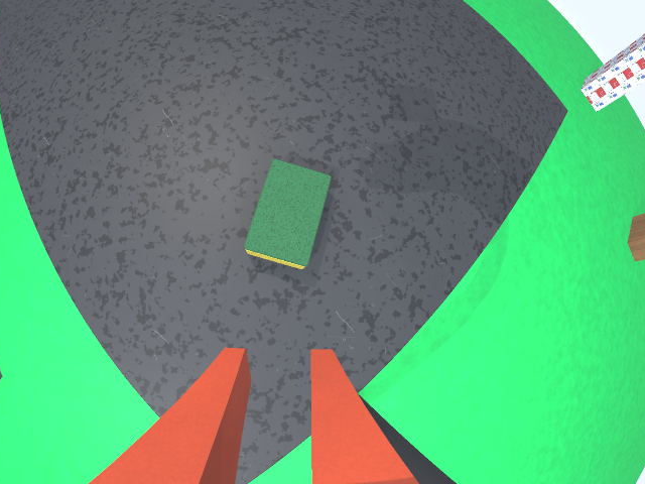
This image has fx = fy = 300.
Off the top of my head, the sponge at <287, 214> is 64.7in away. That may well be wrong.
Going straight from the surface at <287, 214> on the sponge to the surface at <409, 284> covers 6.4in.
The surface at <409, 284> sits 13.5in from the camera.
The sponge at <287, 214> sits 11.6in from the camera.
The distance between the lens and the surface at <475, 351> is 44.4in.
